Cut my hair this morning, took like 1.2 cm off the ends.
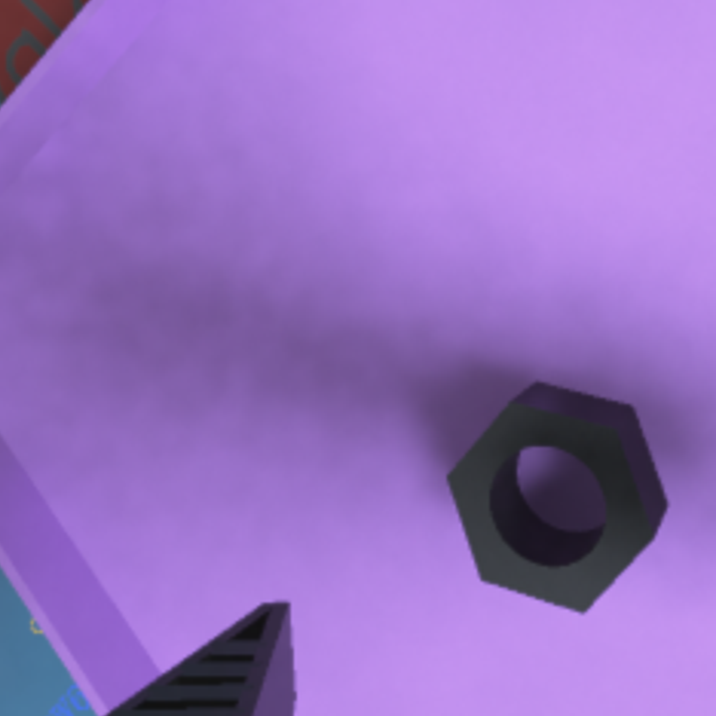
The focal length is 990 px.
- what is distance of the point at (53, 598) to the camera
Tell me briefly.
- The depth is 22.9 cm.
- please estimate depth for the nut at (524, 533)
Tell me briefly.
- It's 18.3 cm away.
